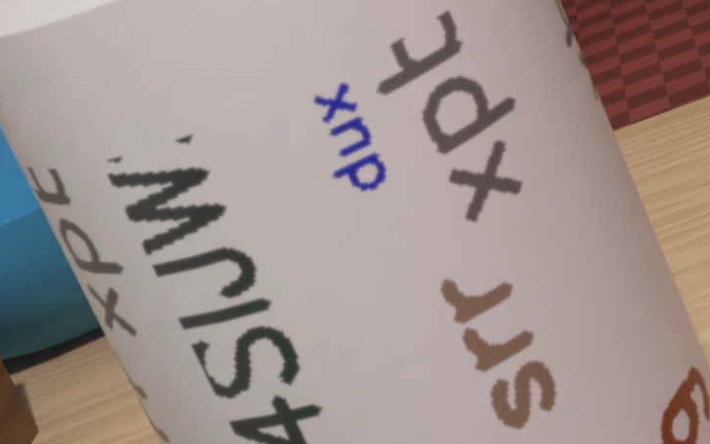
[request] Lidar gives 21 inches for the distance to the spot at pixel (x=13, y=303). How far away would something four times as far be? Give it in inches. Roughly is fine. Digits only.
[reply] 84
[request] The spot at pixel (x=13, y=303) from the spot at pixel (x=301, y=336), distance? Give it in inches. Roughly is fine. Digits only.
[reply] 11
